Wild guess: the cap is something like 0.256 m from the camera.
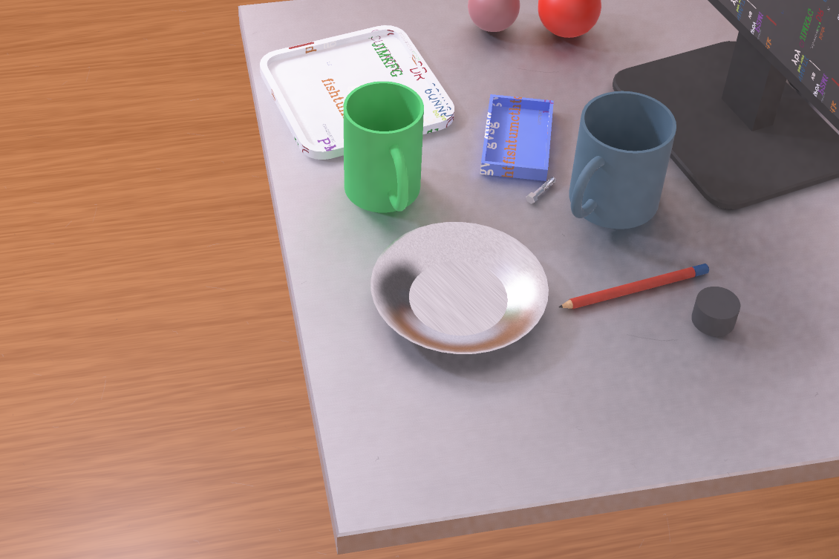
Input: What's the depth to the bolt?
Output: 1.252 m
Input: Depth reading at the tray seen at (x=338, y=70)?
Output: 1.393 m
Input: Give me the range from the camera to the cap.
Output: 1.133 m
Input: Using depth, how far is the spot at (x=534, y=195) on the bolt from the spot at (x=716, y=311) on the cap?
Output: 0.212 m
